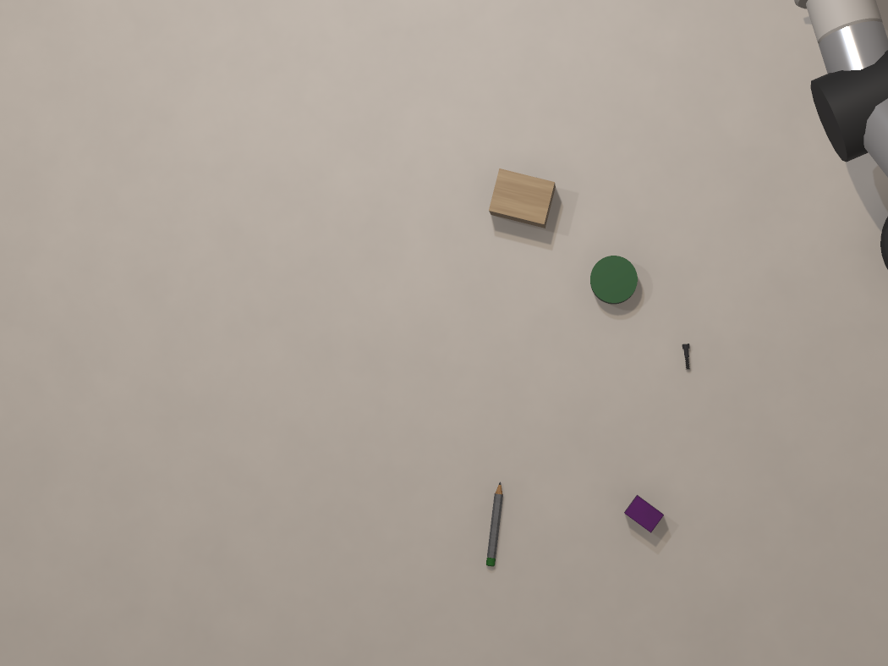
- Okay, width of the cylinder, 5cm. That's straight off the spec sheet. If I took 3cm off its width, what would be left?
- 2cm.
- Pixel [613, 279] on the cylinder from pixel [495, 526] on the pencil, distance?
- Approx. 30cm.
